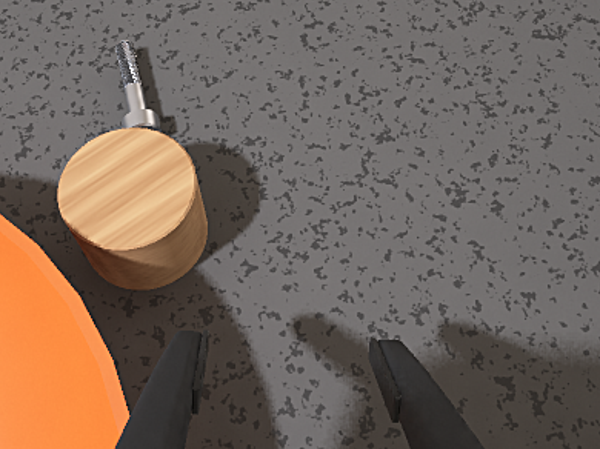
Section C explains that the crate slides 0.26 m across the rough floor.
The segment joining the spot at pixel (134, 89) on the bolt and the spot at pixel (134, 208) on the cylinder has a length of 0.056 m.
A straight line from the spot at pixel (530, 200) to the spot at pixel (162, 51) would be 0.125 m long.
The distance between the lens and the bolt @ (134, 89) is 0.227 m.
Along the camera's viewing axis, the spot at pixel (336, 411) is 0.192 m out.
